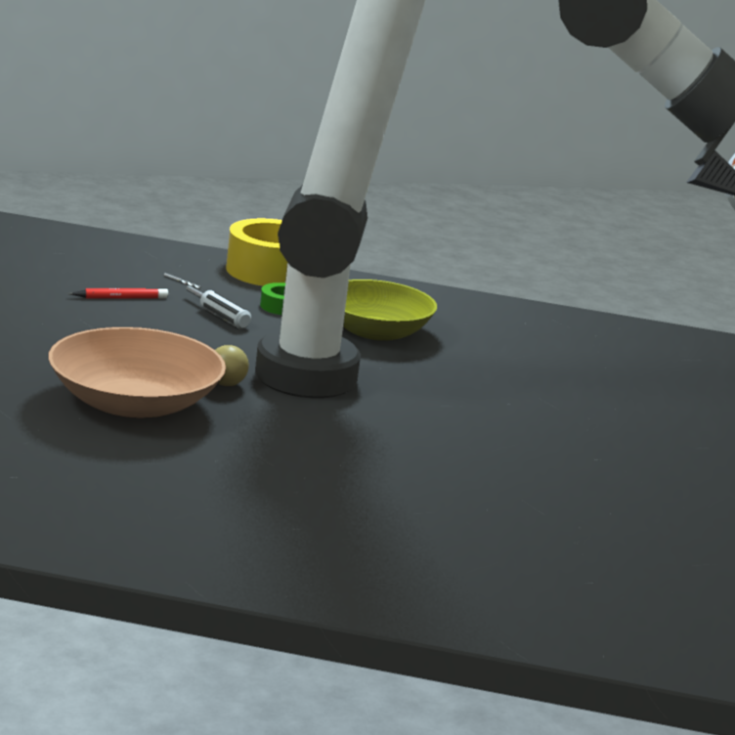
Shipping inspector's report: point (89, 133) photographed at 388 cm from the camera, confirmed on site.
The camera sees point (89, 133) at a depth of 388 cm.
